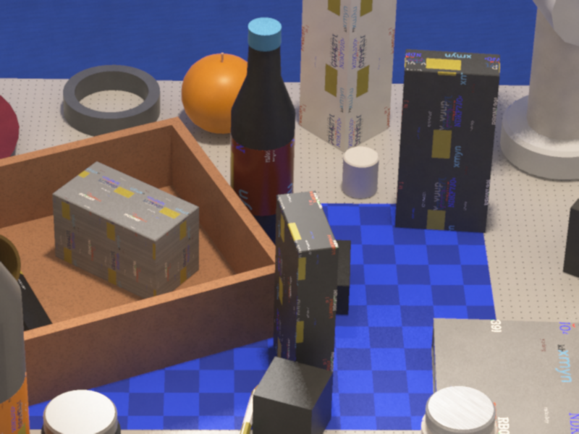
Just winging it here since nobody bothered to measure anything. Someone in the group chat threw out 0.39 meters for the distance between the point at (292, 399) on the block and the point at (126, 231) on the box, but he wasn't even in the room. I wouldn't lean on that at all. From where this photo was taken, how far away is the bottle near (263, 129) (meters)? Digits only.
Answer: 2.12
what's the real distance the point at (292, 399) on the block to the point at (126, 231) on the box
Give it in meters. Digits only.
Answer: 0.26
